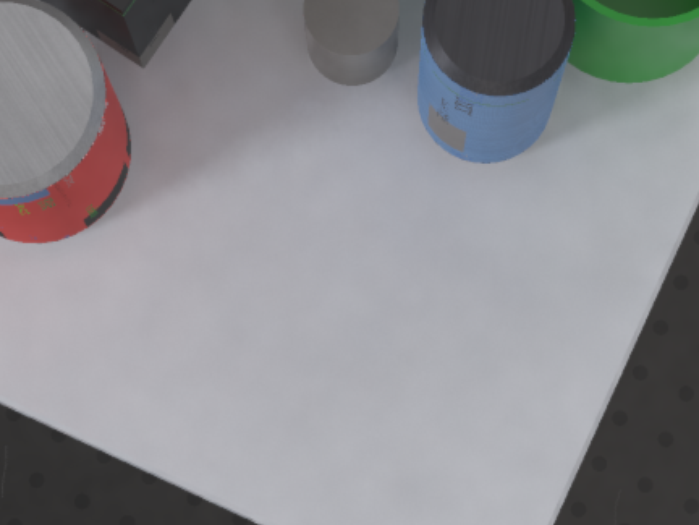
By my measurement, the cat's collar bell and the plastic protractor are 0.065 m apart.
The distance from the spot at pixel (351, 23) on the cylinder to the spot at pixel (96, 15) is 0.096 m.
